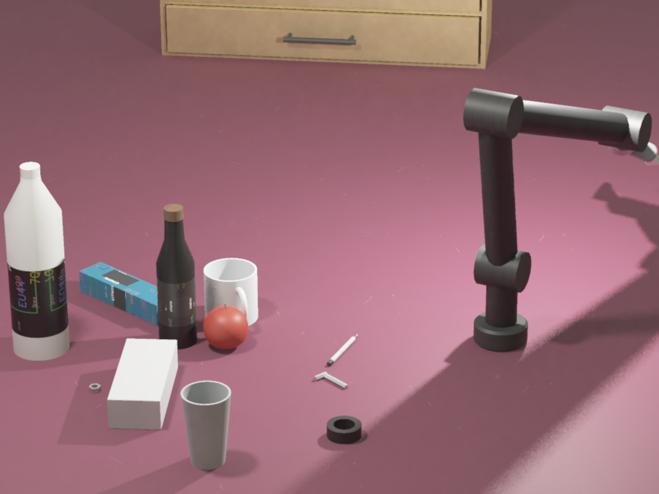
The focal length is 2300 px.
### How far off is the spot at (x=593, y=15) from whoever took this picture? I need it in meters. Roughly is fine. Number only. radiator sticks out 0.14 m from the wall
5

